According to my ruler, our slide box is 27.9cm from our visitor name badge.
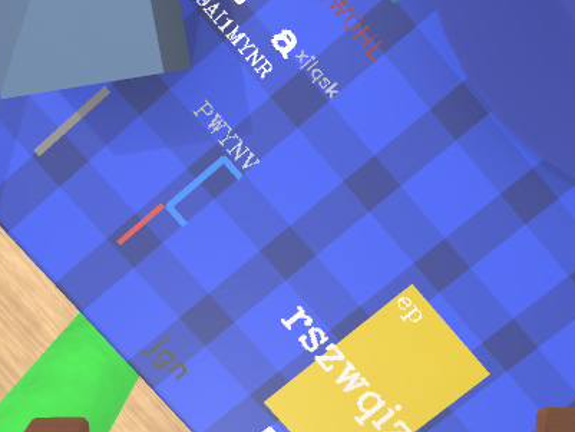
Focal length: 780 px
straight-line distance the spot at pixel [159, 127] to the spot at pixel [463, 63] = 13.6cm
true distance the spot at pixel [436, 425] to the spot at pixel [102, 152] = 20.3cm
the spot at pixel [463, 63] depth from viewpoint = 32cm
